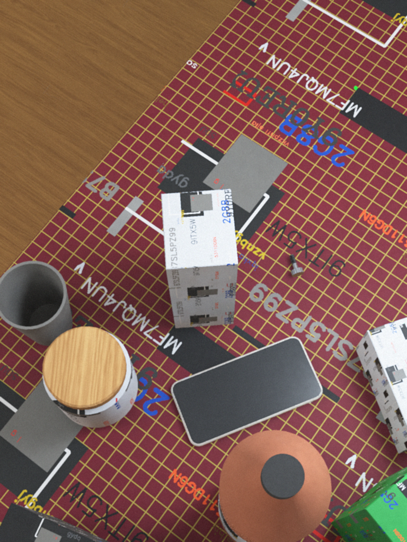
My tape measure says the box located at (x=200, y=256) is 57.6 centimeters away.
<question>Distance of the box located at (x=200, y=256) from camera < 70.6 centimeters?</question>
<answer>yep</answer>
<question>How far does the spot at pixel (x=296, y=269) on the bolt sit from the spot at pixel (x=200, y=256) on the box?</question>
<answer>16.6 centimeters</answer>
